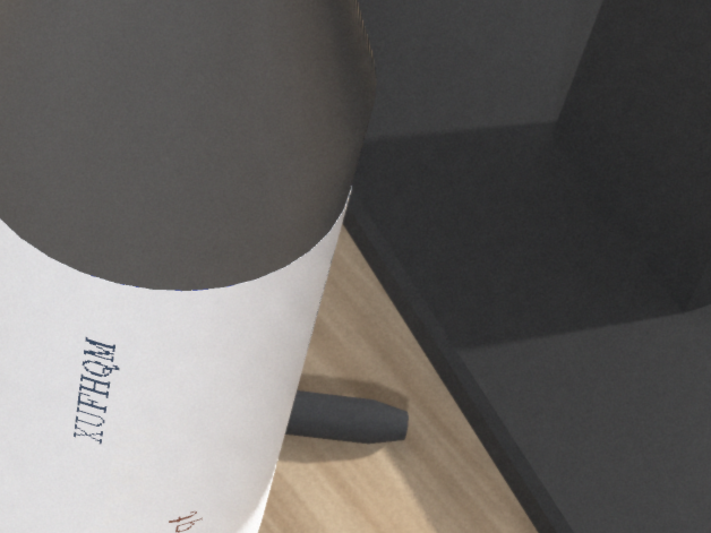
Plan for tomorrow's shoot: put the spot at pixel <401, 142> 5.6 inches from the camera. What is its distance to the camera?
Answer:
16 inches
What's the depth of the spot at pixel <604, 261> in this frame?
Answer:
15.5 inches
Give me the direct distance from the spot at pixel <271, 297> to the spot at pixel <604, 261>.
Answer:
6.1 inches
